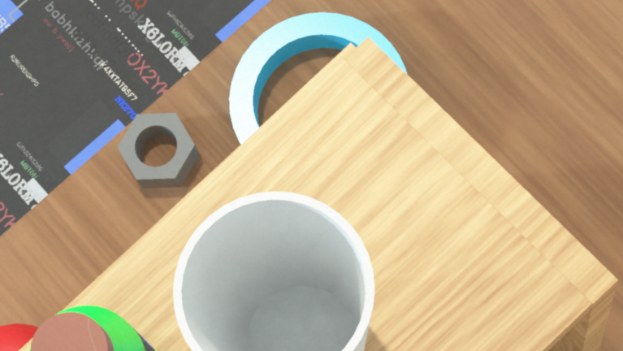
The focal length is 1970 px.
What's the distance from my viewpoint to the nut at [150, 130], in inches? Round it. 44 inches.
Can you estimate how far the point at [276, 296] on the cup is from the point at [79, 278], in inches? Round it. 12 inches.
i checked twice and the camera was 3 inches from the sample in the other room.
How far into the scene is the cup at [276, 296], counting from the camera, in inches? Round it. 33 inches.
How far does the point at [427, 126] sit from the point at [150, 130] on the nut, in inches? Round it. 12 inches.
